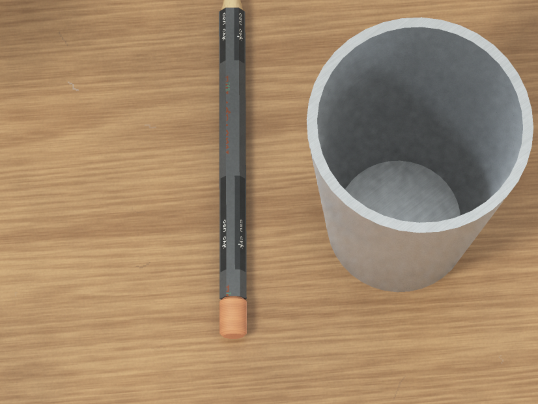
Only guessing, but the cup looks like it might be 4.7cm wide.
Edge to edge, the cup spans 6.4cm.
